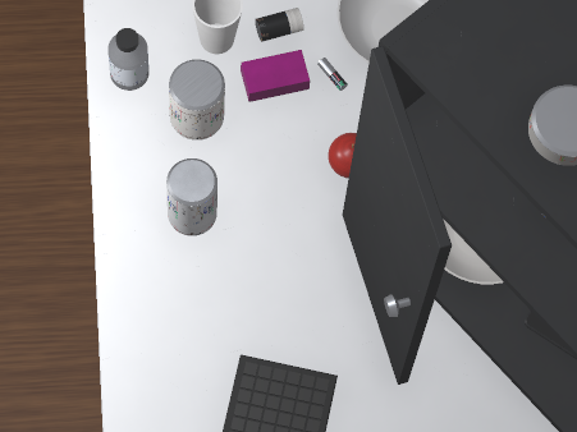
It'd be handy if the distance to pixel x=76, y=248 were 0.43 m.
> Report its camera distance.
The camera is 3.83 m from pixel x=76, y=248.
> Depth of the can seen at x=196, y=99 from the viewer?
Somewhere near 2.89 m.
